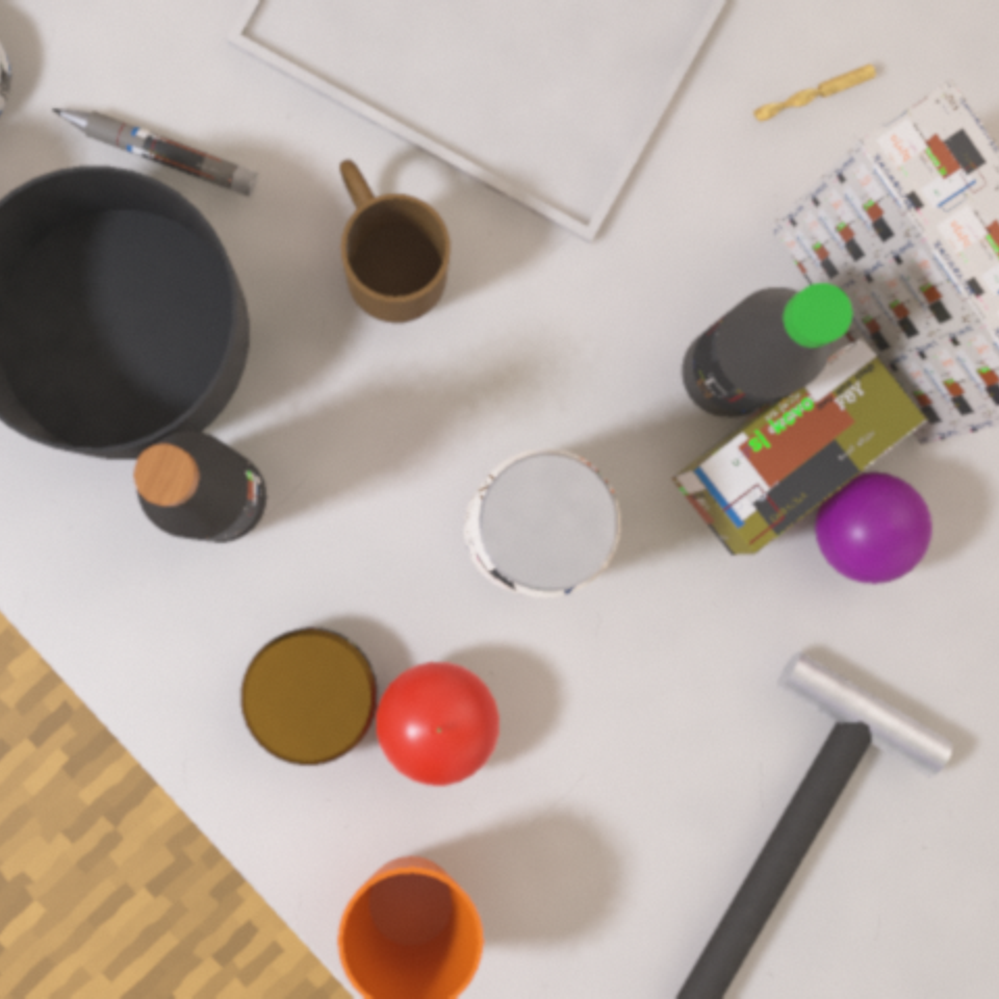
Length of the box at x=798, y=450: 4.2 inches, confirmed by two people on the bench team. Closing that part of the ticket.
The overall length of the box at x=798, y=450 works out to 4.2 inches.
